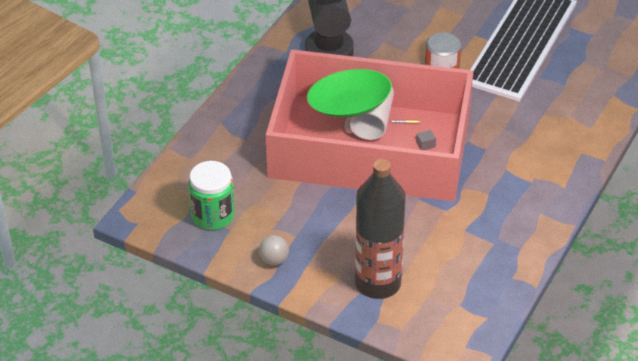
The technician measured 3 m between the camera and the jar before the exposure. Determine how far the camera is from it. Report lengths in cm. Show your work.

Depth = 300.0 cm (from the question)
Answer: 300.0 cm
